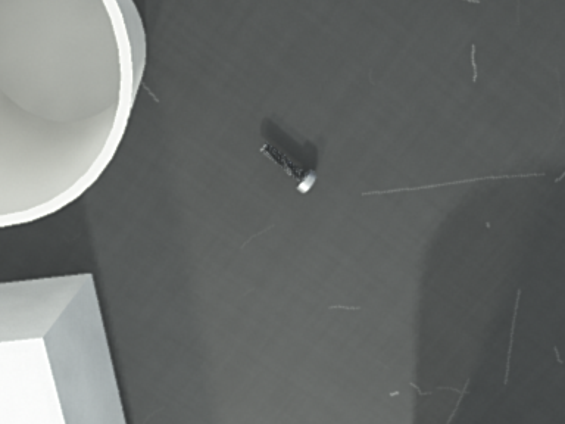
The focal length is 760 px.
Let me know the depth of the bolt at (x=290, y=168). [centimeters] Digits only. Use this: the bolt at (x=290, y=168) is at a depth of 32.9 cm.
32.9
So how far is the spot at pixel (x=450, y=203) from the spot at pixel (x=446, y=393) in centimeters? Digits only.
9.6
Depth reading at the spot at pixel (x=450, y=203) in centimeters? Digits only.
33.8
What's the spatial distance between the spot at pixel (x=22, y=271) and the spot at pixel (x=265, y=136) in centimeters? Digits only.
12.9
